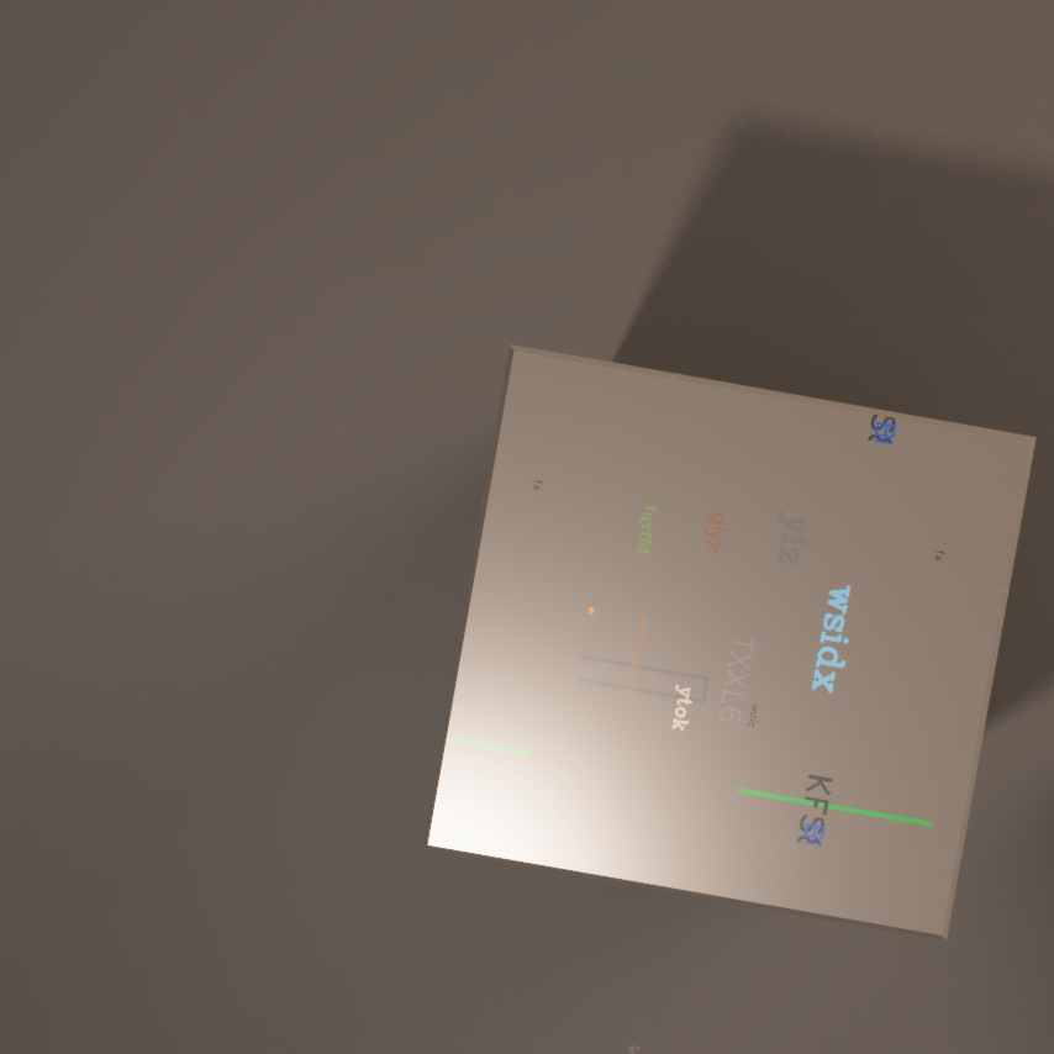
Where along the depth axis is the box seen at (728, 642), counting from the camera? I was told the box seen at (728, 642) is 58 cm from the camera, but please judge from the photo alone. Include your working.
Actual size ≈ 7.2 cm
Opposite edges: (465, 596), (990, 689)
Size in the image = sqrt((990 - 465)^2 + (689 - 596)^2) = 533 px
Focal length ≈ 3190 px
Distance from the camera = focal length * actual size / size in the image = 3190 * 7.2 / 533 = 43.1 cm
